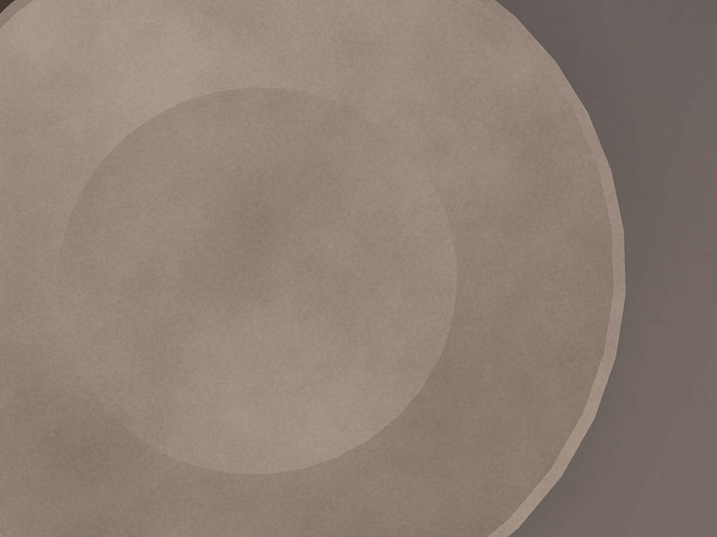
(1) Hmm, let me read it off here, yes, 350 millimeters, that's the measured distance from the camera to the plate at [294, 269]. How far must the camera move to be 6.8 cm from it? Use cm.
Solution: 28.2 cm.
